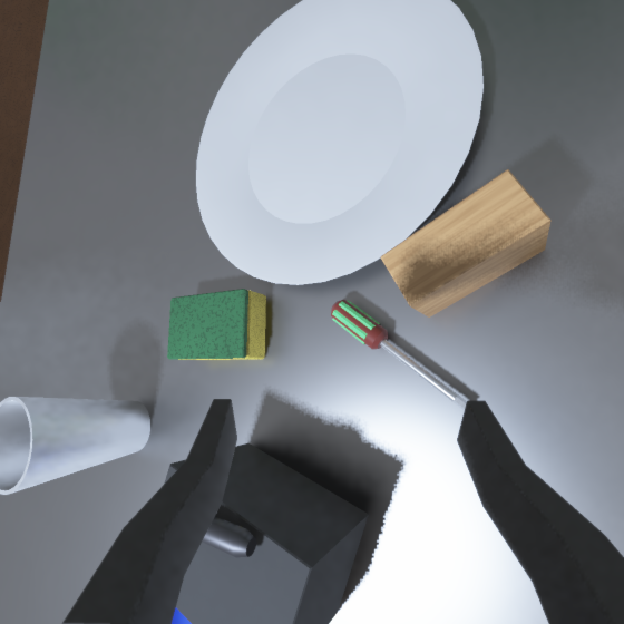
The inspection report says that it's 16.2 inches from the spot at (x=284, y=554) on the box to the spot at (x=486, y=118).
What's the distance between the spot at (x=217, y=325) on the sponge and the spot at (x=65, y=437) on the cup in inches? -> 8 inches
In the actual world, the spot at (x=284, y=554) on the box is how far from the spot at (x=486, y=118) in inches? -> 16.2 inches
